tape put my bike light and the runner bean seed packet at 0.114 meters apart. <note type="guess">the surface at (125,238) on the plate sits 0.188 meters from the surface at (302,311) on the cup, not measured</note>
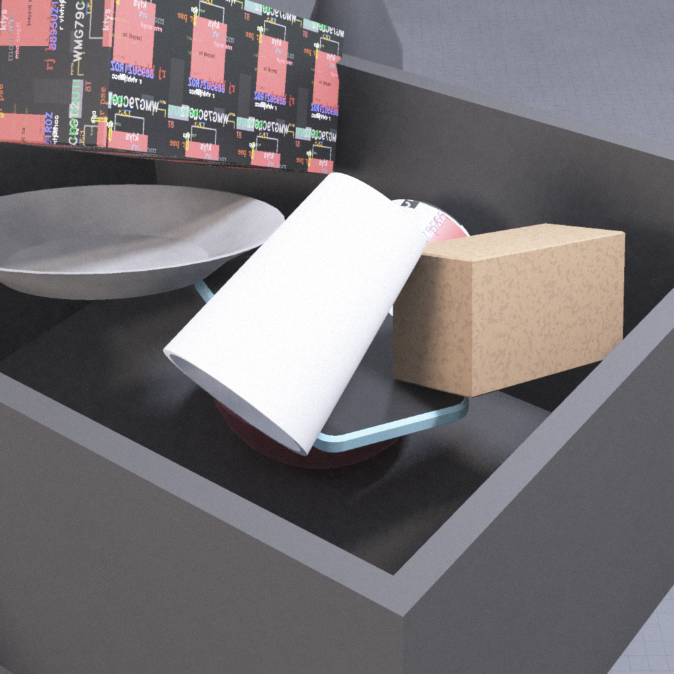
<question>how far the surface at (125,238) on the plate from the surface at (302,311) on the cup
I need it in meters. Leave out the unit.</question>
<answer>0.201</answer>
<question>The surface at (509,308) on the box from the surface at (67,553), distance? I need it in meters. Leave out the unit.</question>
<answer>0.196</answer>
